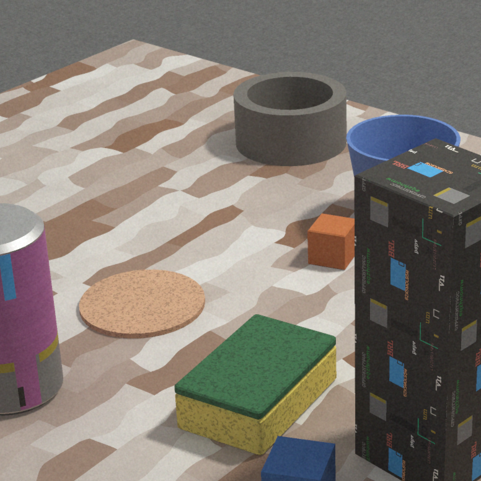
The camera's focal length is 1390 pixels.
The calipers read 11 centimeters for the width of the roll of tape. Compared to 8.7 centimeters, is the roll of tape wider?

yes

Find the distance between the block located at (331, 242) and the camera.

roughly 117.8 centimeters

